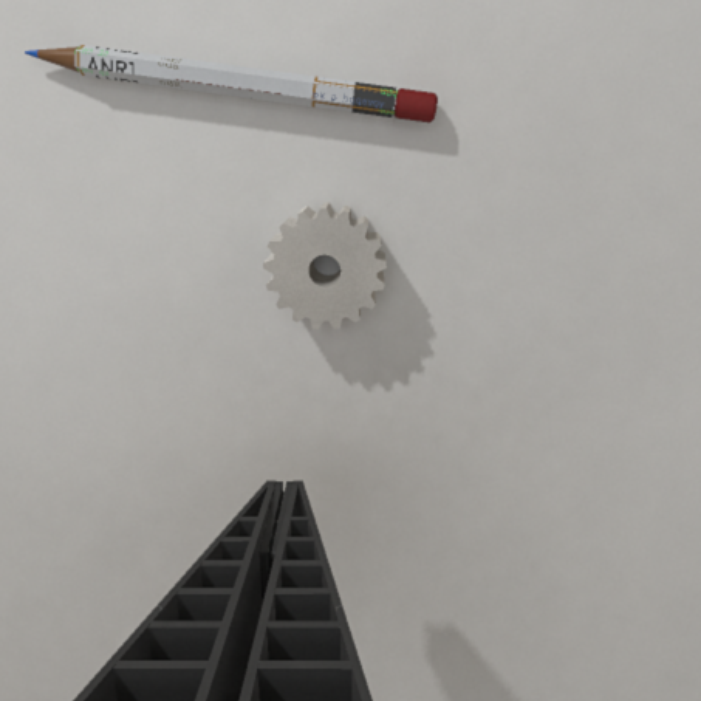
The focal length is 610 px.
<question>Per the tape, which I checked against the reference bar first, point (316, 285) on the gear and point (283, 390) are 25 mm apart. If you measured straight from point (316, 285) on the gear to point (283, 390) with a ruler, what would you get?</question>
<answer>25 mm</answer>
